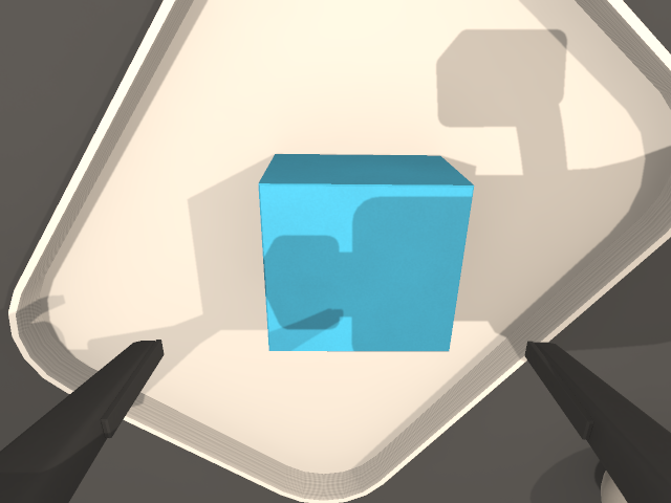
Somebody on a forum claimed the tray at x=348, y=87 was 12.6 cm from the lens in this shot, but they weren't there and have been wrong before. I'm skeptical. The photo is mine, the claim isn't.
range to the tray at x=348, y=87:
16.2 cm.
